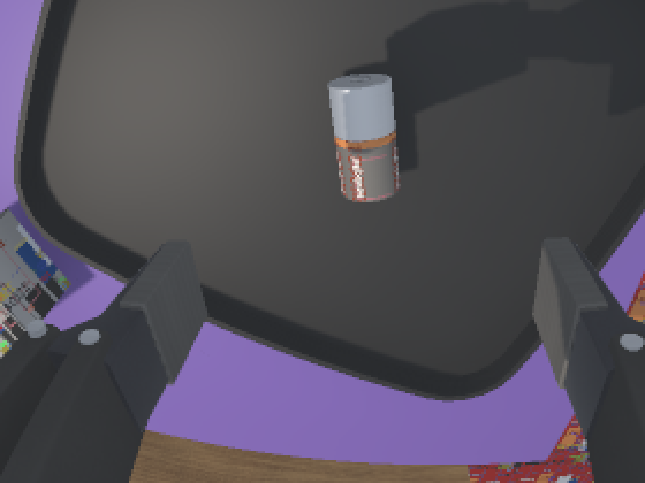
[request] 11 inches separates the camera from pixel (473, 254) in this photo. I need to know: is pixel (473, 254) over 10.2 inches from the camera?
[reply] Yes
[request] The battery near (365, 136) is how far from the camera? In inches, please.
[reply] Approximately 8.5 inches
